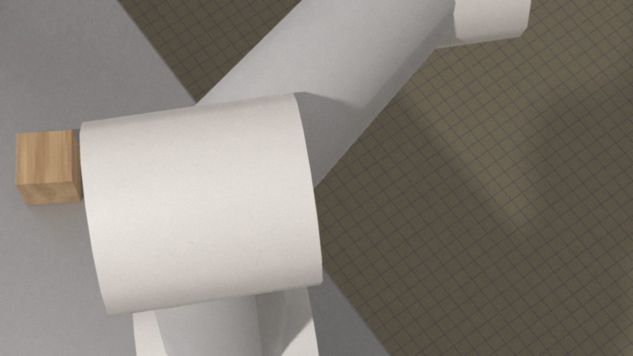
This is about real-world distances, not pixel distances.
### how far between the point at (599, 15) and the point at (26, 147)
It's about 114.5 centimeters.

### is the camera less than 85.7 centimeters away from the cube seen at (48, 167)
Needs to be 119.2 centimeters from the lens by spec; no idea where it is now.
no

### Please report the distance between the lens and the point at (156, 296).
It's 72.1 centimeters away.

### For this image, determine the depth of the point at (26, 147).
Approximately 113.6 centimeters.

